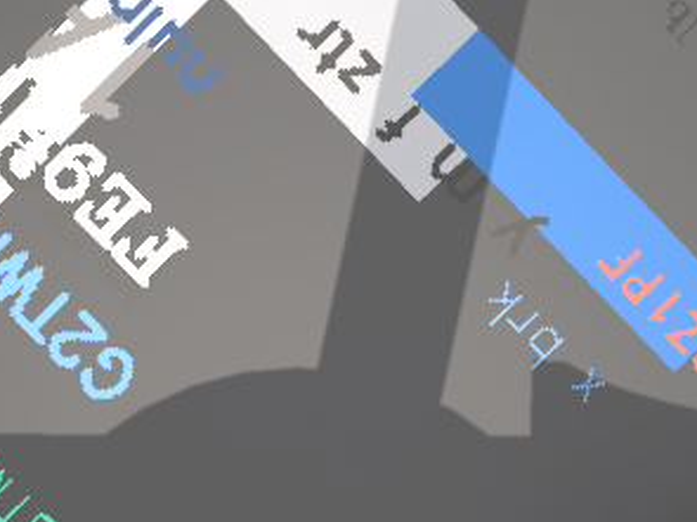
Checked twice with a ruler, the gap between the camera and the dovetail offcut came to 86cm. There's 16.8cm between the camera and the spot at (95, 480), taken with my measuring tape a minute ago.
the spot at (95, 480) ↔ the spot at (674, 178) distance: 6.8cm
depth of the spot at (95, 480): 16.8cm
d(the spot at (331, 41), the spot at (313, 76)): 0.4cm
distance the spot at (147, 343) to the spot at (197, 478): 1.5cm
